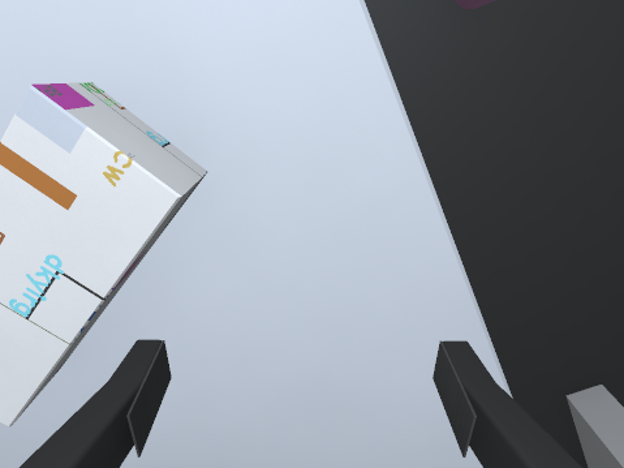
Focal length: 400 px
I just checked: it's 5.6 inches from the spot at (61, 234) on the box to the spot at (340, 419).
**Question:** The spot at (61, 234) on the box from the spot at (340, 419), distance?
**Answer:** 5.6 inches

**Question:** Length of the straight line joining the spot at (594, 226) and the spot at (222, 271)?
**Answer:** around 42 inches

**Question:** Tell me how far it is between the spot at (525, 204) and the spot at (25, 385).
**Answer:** around 39.6 inches

